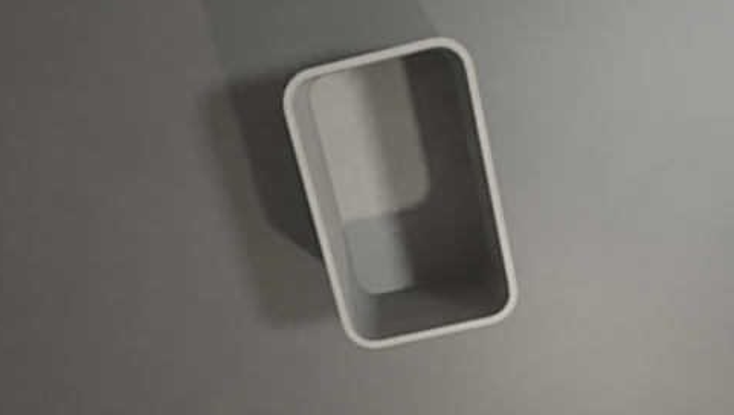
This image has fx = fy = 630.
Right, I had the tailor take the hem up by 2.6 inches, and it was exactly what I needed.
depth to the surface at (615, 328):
16.4 inches
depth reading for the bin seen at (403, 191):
15.8 inches
